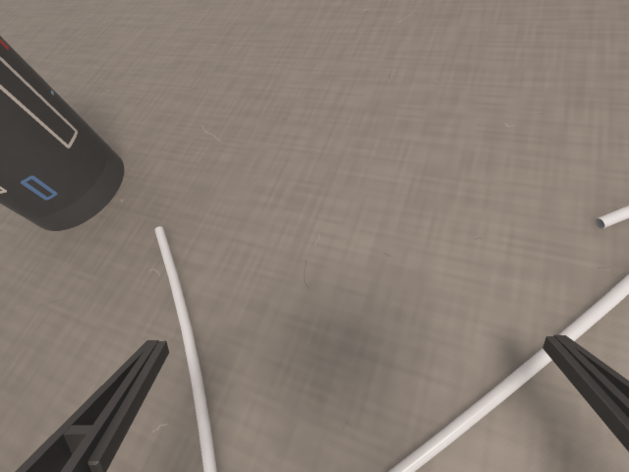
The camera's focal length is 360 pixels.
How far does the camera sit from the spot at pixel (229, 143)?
223 mm
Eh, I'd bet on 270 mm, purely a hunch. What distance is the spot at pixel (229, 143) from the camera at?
223 mm
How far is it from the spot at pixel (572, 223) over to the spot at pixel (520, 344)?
58 mm
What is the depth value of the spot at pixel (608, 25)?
203 mm
